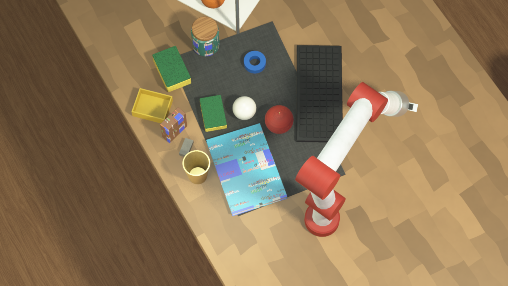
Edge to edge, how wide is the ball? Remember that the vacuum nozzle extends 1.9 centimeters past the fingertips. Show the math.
Depth ≈ 312.2 cm
Edges: (232, 108), (255, 108)
Apparent span = 255 - 232 = 23 px
Focal length ≈ 1120 px
True span = depth * apparent span / focal length = 312.2 * 23 / 1120 = 6.4 cm
